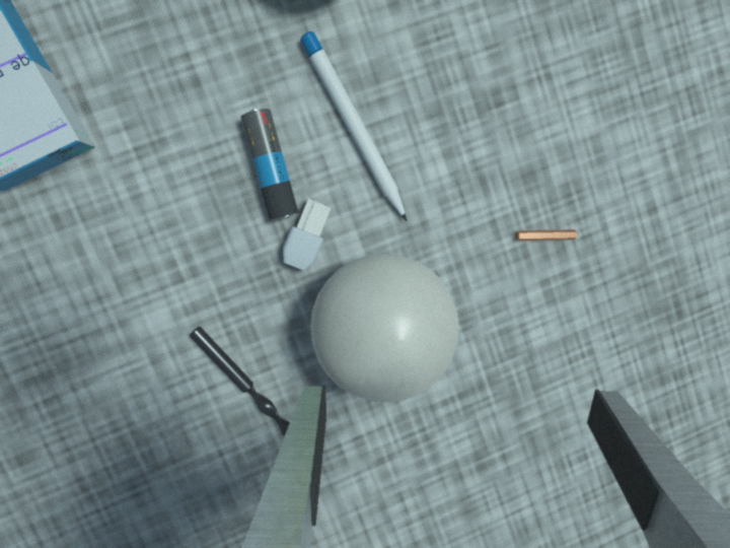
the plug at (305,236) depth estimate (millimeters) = 261
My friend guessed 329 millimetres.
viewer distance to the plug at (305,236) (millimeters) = 261
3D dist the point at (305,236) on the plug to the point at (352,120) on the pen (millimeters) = 60
